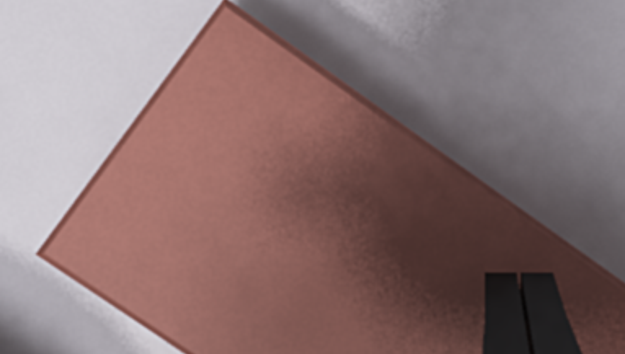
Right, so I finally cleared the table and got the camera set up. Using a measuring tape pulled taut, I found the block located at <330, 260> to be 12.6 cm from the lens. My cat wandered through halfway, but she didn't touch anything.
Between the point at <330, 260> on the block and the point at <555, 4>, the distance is 6.1 cm.
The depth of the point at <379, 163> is 12.5 cm.
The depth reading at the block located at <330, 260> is 12.6 cm.
